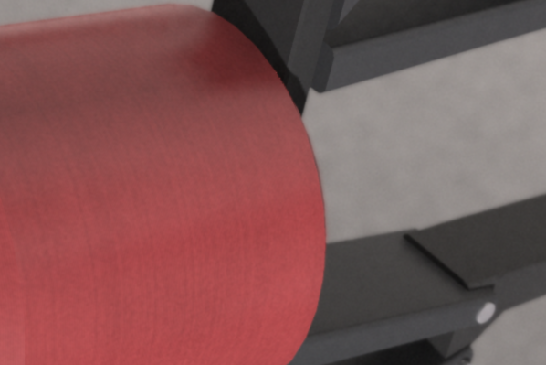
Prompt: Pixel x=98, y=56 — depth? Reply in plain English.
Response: Pixel x=98, y=56 has a depth from the camera of 22.5 centimeters.

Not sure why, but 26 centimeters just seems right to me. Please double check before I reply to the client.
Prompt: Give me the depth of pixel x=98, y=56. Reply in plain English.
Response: The distance between the lens and pixel x=98, y=56 is 22.5 centimeters.

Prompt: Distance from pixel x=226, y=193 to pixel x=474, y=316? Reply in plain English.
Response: The direct distance between pixel x=474, y=316 and pixel x=226, y=193 works out to 9.9 centimeters.

